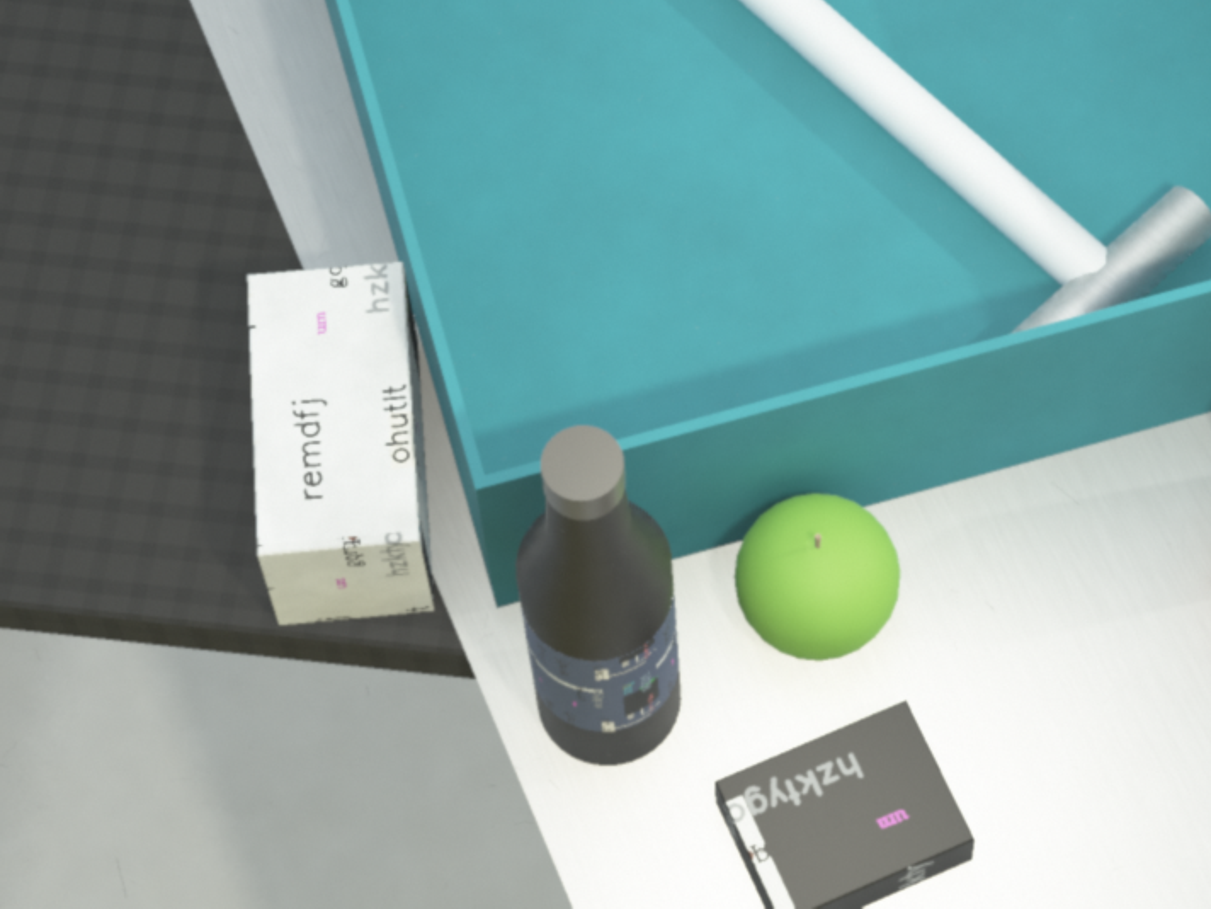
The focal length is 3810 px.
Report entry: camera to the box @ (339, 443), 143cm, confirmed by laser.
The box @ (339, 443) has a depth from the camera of 143cm.
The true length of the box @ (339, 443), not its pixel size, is 13cm.
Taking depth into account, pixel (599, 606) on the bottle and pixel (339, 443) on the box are 16cm apart.
